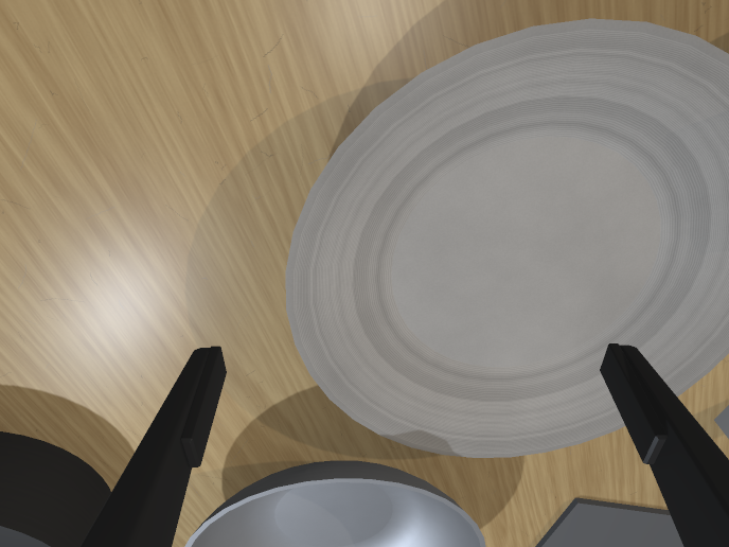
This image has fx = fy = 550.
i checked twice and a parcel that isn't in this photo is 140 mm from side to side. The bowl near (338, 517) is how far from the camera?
The bowl near (338, 517) is at a depth of 344 mm.
